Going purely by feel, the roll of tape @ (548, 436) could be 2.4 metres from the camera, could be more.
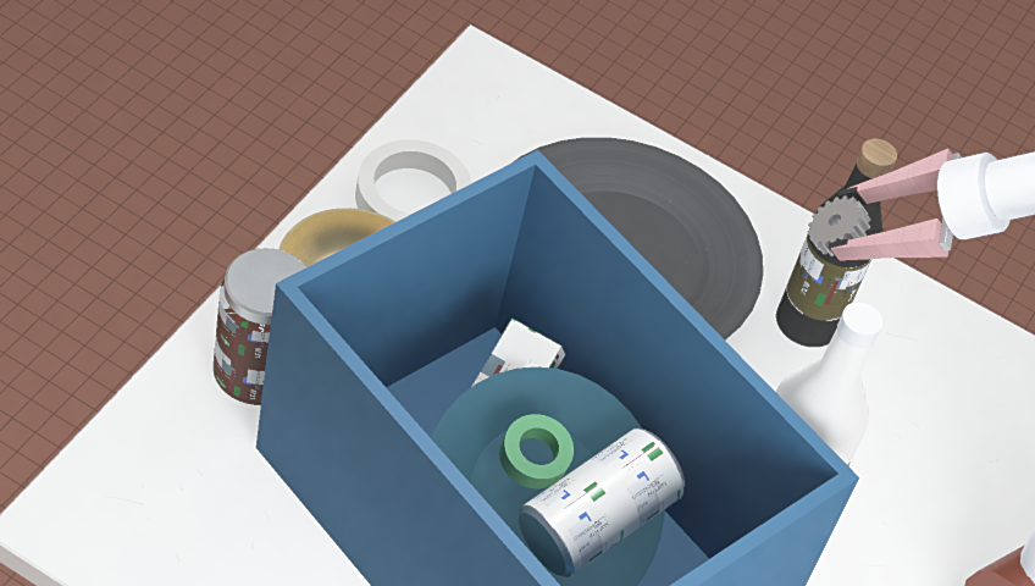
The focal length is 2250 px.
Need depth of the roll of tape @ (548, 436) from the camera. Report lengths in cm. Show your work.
Physical size ≈ 5.4 cm
Edge pixels: (504, 435), (567, 467)
Apparent size = √((567 − 504)² + (467 − 435)²) = 71 px
Depth = focal length × physical size / apparent size = 2250 × 5.4 / 71 = 171.1 cm
